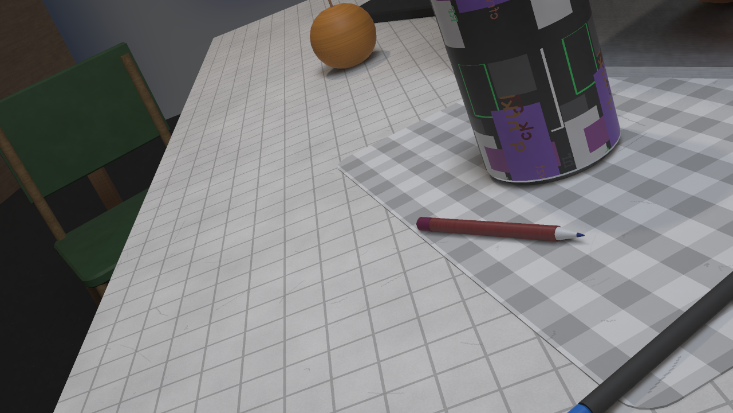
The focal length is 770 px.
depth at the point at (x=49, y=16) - 542.8 cm
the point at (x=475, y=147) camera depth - 46.8 cm
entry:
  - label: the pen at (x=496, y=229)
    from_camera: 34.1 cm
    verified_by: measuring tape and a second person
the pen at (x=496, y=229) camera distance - 34.1 cm
